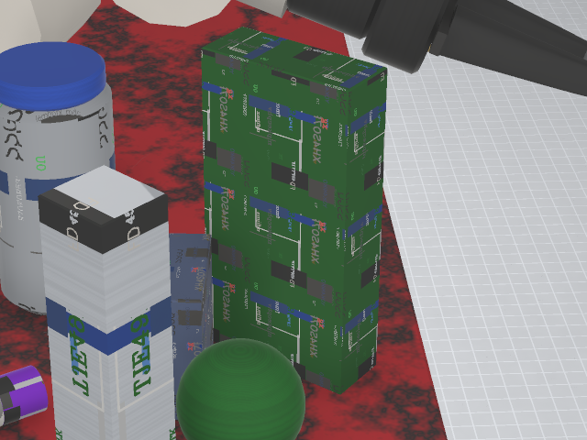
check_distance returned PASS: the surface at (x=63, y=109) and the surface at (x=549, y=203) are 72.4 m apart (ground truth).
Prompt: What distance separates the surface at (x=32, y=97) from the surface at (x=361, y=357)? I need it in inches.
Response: around 9.2 in

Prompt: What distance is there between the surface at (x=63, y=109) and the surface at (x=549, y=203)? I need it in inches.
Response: It looks closer to 72.4 in, so I'd double-check that 72.4 m.

